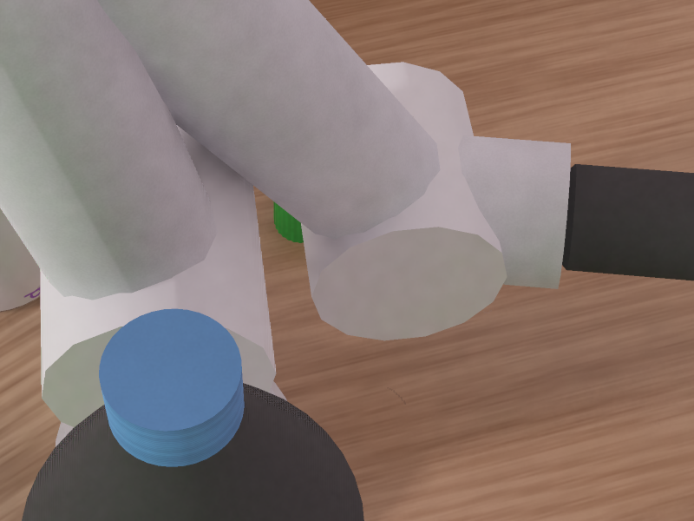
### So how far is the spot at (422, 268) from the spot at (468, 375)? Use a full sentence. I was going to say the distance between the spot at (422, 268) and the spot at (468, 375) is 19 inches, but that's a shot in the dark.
Measured in 3D, the distance from the spot at (422, 268) to the spot at (468, 375) is 4.8 inches.

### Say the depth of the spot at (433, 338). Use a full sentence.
The camera sees the spot at (433, 338) at a depth of 26.5 inches.

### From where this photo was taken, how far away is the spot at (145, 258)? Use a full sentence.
The distance from the camera to the spot at (145, 258) is 17.5 inches.

